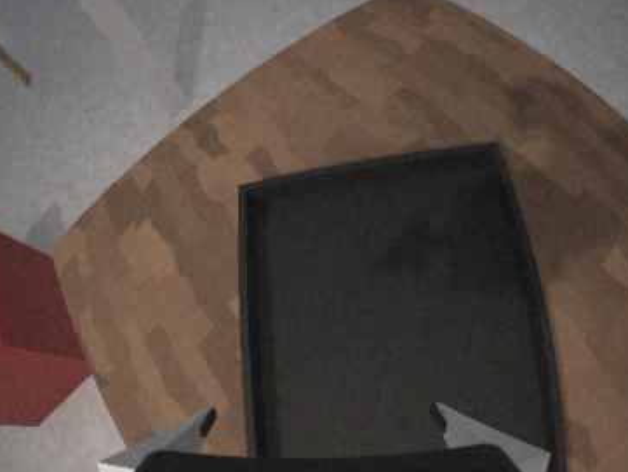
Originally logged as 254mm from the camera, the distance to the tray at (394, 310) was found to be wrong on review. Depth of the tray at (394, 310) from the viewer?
Its depth is about 238mm.
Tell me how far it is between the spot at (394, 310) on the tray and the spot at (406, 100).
That's roughly 184mm.
